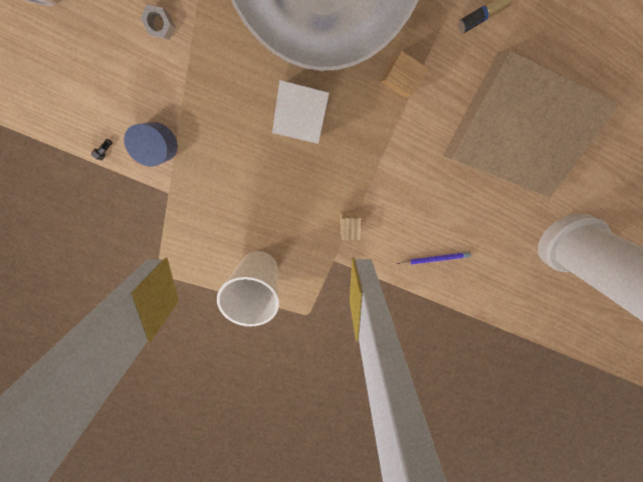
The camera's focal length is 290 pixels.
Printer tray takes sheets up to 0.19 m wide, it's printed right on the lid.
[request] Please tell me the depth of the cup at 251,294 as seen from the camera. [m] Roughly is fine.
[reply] 0.42 m
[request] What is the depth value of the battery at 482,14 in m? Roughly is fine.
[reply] 0.3 m
